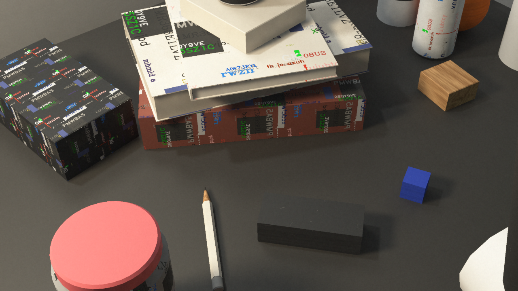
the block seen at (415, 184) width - 1 in
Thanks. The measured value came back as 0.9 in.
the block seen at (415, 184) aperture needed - 0.9 in
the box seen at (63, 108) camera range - 24.6 in
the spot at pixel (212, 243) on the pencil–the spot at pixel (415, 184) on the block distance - 7.6 in
